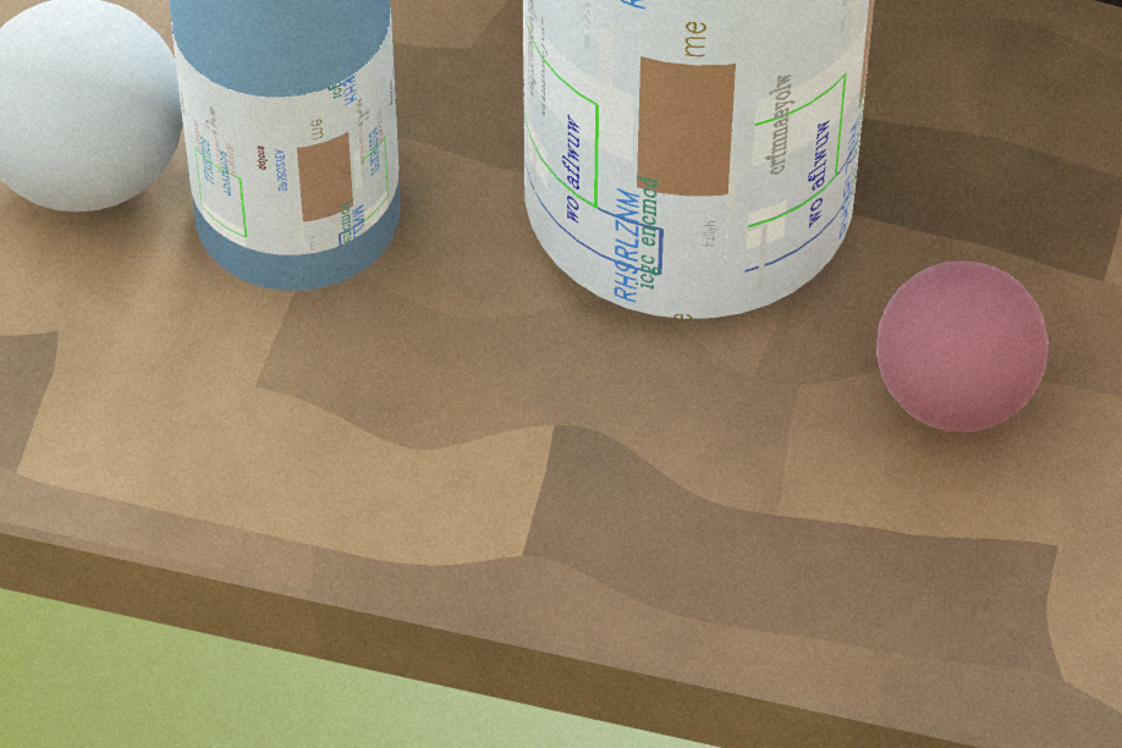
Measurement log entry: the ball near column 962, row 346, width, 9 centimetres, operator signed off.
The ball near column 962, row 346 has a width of 9 centimetres.
